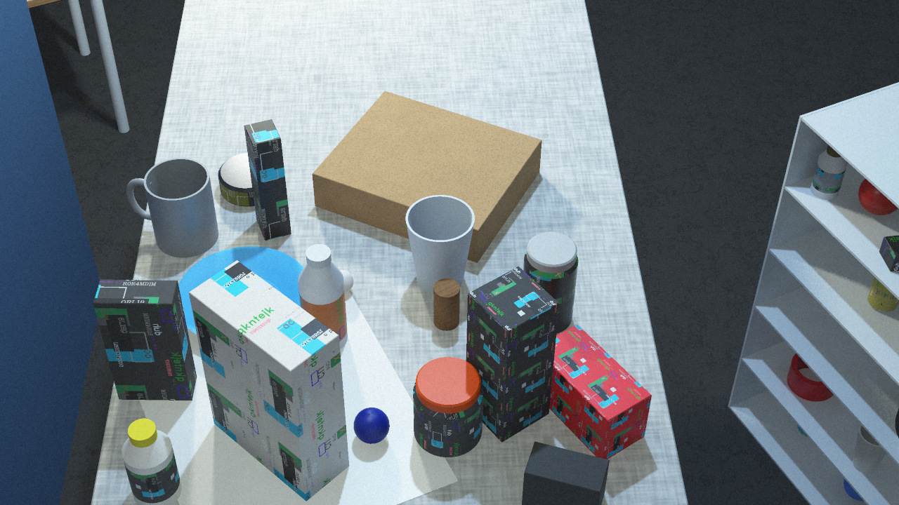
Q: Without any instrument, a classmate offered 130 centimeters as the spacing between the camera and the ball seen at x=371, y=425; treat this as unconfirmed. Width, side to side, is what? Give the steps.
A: Distance: about 152.1 cm
Opposite edges: (358, 438), (383, 413)
Size in the image = sqrt((383 - 358)^2 + (438 - 413)^2) = 35 px
Focal length: about 1300 px
Physical size = distance * size in the image / focal length = 152.1 * 35 / 1300 = 4.1 cm
